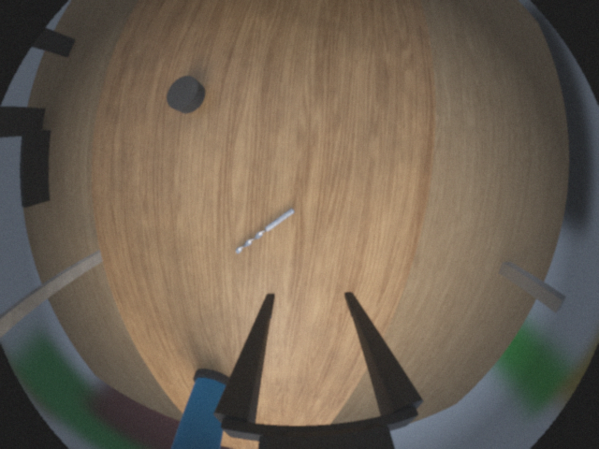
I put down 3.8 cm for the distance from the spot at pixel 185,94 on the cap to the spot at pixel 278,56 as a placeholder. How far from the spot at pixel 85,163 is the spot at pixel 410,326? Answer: I'd say 296.7 cm.
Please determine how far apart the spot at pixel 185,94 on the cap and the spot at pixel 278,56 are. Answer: That's roughly 10.9 cm.
